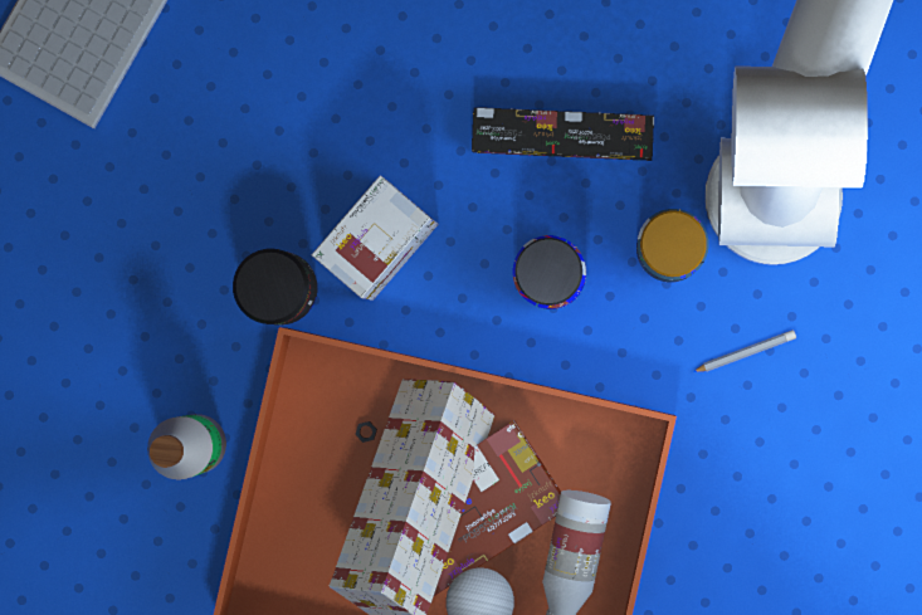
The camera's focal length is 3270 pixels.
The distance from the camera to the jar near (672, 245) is 3.1 meters.
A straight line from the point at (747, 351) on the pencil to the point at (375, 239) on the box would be 0.4 meters long.
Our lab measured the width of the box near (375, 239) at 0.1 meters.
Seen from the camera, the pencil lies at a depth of 3.3 meters.
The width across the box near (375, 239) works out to 0.1 meters.
